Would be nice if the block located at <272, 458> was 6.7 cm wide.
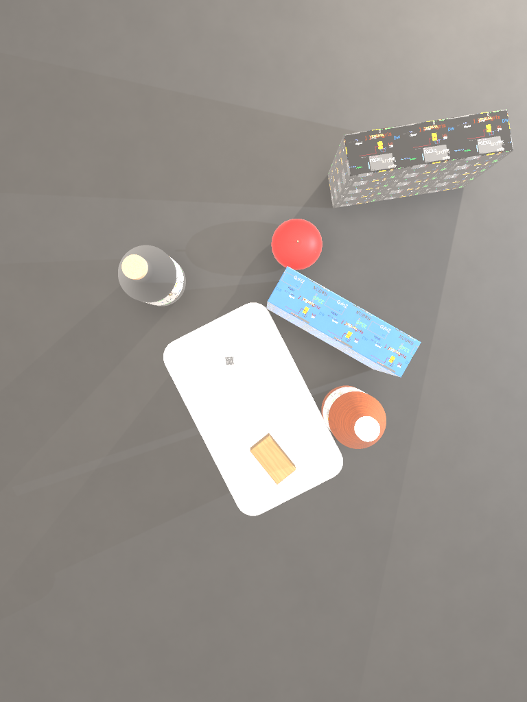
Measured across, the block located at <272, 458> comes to 3.4 cm.
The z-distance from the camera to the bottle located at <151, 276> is 117.8 cm.
